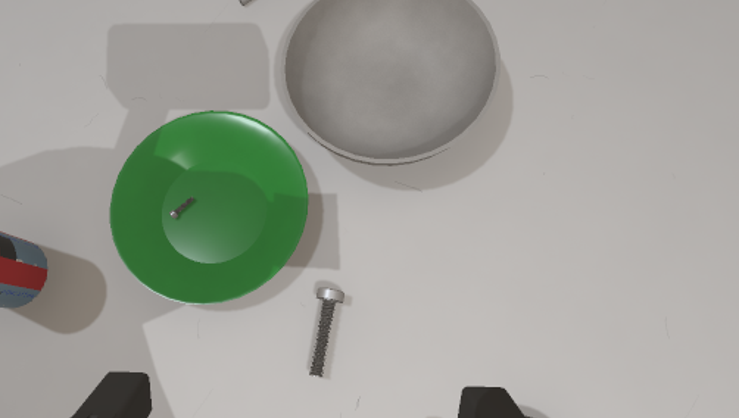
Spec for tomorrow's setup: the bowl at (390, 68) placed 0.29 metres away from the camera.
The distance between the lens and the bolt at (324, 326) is 0.285 metres.
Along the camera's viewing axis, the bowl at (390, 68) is 0.36 metres out.
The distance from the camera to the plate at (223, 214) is 0.314 metres.
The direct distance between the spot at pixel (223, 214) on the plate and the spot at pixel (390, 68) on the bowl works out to 0.172 metres.
